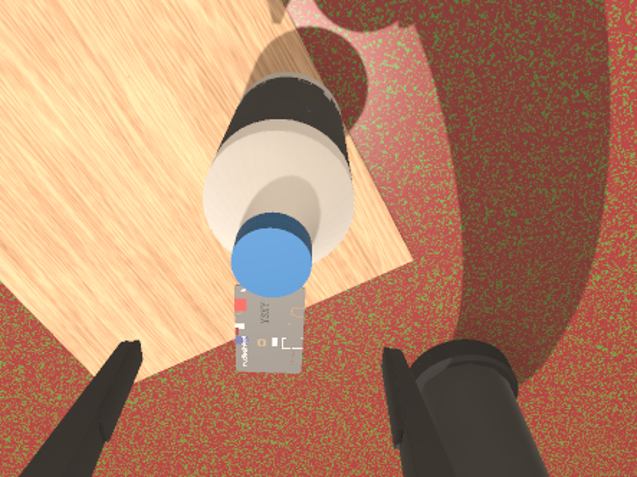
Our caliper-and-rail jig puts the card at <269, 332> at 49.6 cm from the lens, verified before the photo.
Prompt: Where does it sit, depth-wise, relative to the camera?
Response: 49.6 cm.

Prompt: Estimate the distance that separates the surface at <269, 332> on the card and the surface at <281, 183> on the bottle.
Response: 27.1 cm.

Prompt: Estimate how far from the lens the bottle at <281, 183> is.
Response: 25.1 cm.

